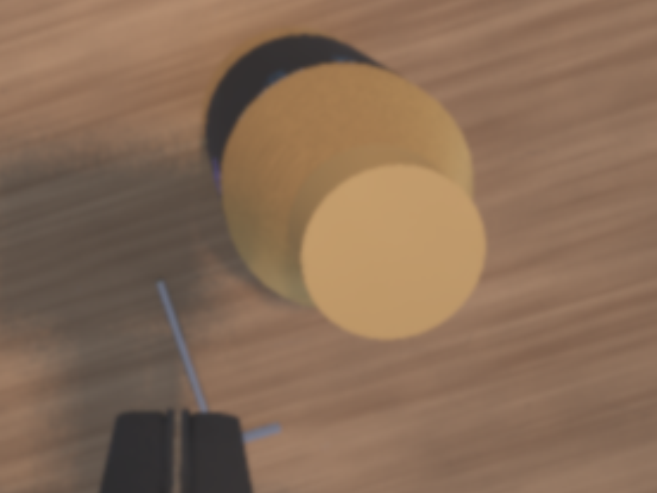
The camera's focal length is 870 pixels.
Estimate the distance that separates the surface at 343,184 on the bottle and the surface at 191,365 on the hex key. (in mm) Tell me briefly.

Around 130 mm, point to point.

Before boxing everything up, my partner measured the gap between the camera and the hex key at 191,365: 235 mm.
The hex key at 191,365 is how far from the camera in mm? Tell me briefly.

It's 235 mm, as stated.

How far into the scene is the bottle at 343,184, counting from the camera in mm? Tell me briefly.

129 mm.

